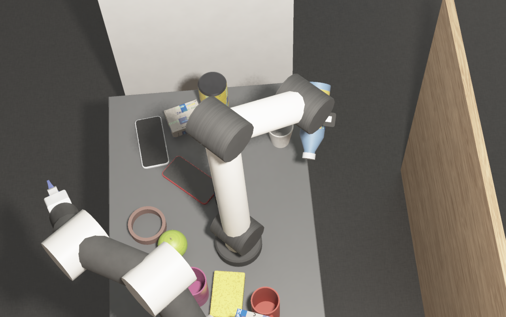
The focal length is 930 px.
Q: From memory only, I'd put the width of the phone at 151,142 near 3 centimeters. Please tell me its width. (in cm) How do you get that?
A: Distance from the camera ≈ 240.5 cm
Endpoints: (139, 144), (165, 140)
Span in pixels = √((165 − 139)² + (144 − 140)²) = 26 px
Real span = distance from the camera × span in pixels / focal length = 240.5 × 26 / 930 = 6.7 cm
